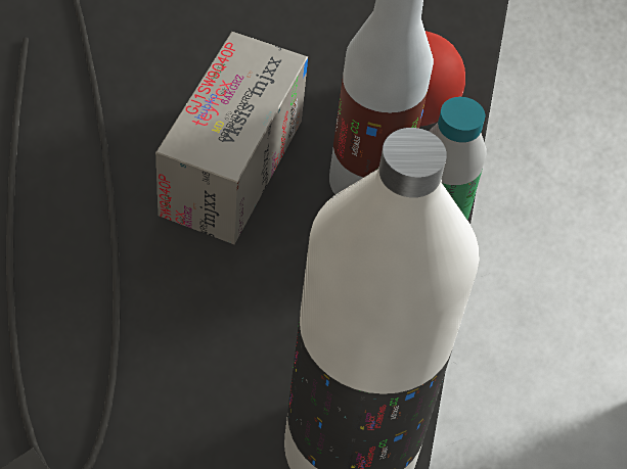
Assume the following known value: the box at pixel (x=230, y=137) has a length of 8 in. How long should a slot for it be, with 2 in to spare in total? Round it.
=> It works out to 10 in.
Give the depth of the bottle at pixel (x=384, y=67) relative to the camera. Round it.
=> The depth is 44 in.
